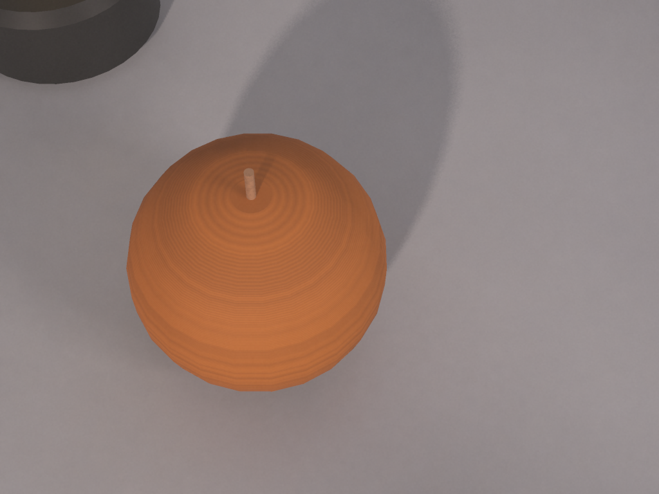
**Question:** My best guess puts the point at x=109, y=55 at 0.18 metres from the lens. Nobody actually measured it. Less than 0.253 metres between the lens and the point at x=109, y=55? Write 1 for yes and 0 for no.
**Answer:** 0

